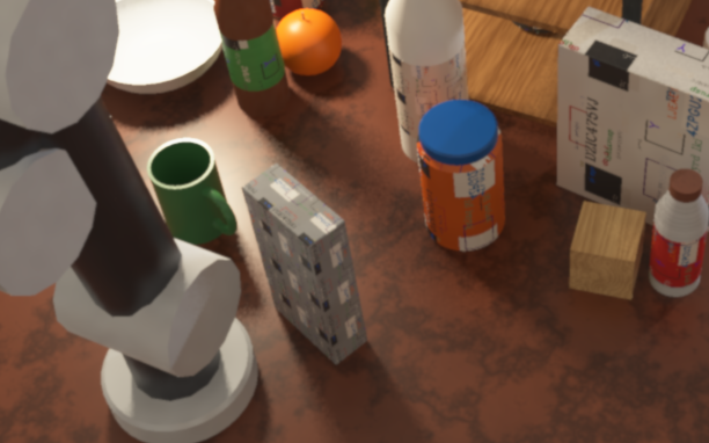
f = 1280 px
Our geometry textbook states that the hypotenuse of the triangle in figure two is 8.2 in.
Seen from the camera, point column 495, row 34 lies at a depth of 58.2 in.
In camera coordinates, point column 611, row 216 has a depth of 48.2 in.
